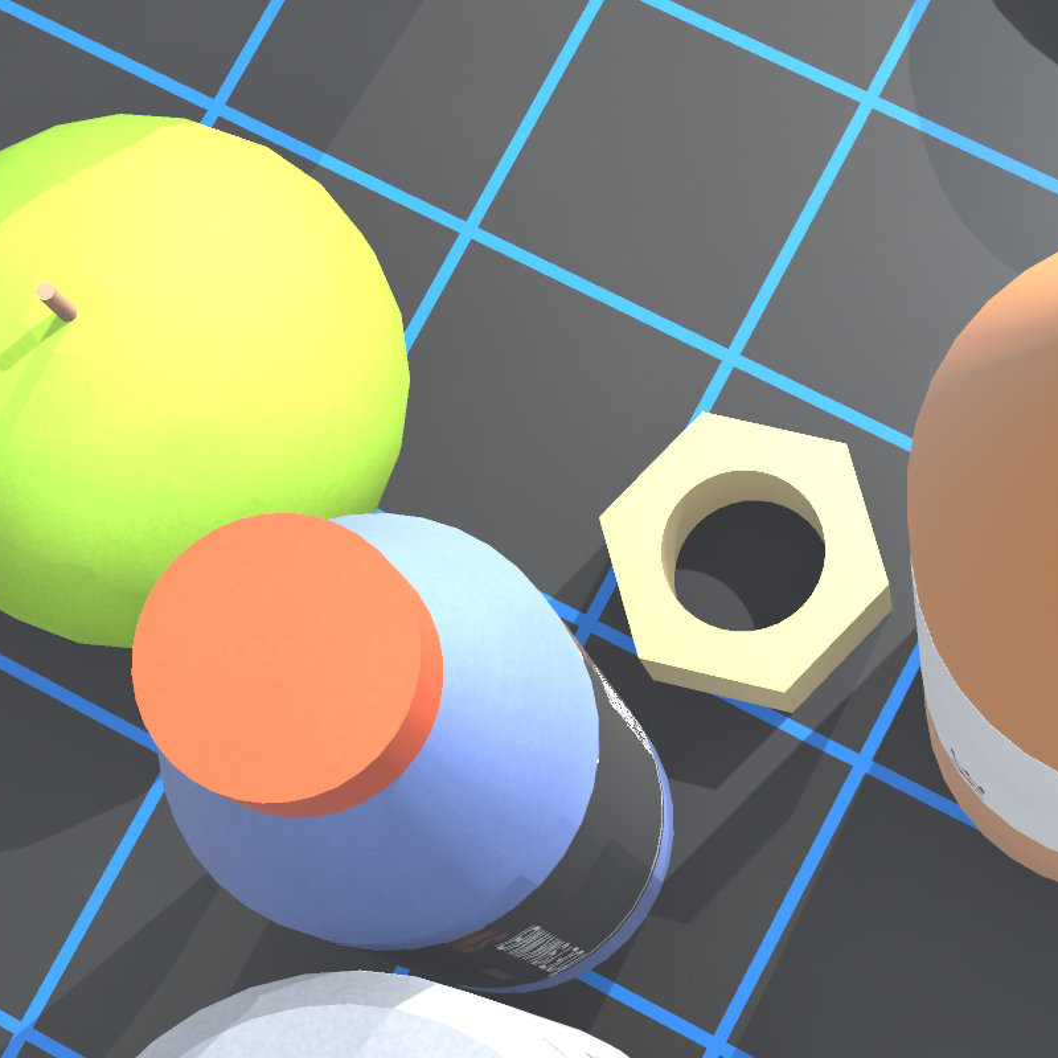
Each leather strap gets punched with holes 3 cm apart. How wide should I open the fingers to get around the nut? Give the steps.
Distance ≈ 42.8 cm
Opposite edges: (623, 599), (870, 525)
Size in the image = sqrt((870 - 623)^2 + (599 - 525)^2) = 258 px
Focal length ≈ 2890 px
True size = distance * size in the image / focal length = 42.8 * 258 / 2890 = 3.8 cm
